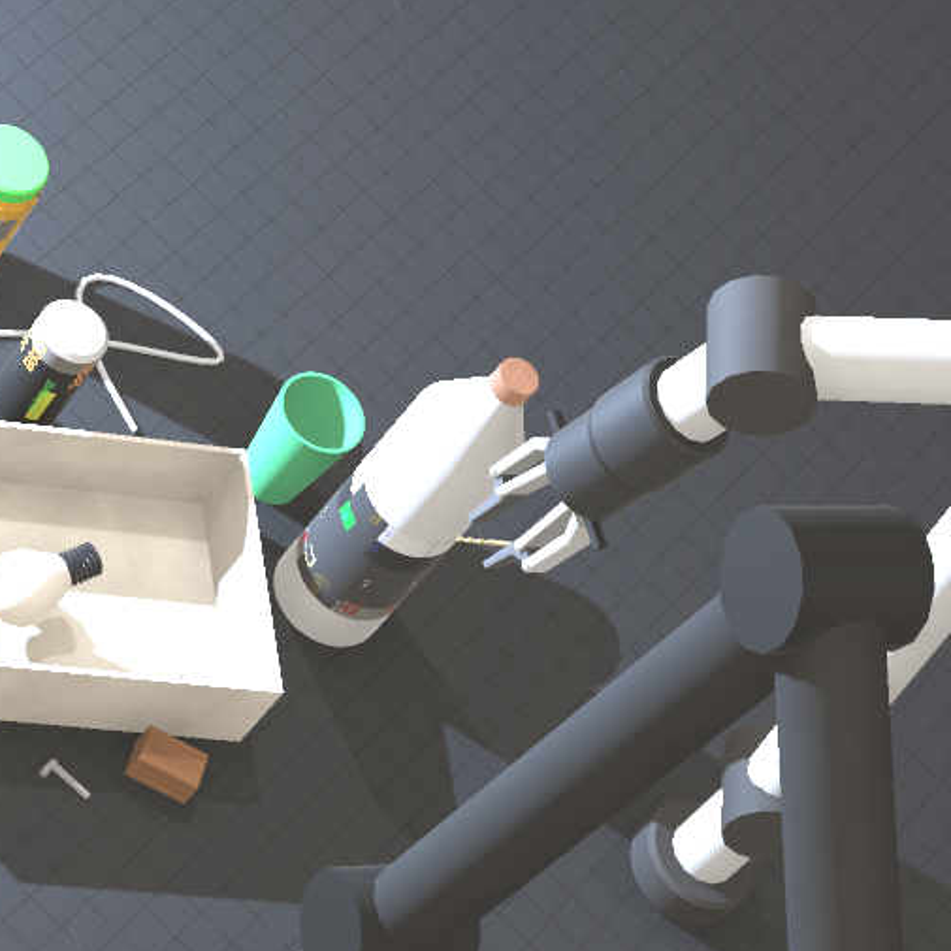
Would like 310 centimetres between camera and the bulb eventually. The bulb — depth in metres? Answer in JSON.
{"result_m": 3.27}
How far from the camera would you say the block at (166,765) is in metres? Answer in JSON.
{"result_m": 3.29}
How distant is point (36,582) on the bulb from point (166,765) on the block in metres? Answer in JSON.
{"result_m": 0.16}
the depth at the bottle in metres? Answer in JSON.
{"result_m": 3.29}
